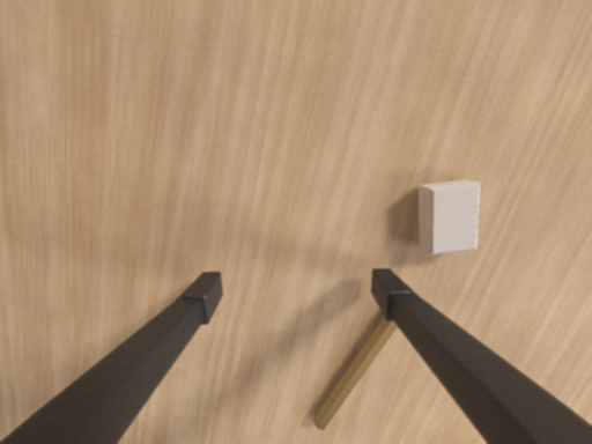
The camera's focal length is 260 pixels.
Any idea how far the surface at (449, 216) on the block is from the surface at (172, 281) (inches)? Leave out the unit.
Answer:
4.8
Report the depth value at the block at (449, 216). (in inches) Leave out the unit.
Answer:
4
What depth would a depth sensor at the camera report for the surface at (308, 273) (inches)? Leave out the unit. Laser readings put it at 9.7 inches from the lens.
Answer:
9.7
